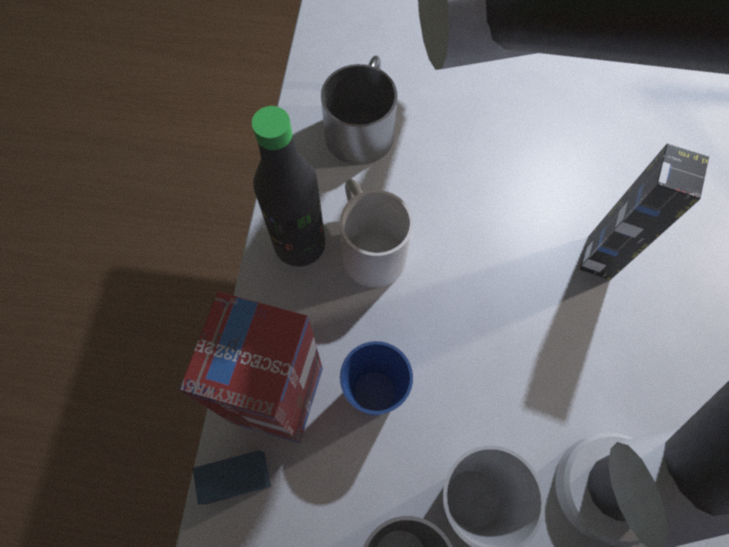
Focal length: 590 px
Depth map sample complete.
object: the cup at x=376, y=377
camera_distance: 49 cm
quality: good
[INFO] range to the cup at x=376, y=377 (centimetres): 49
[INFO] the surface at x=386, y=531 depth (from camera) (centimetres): 42.1
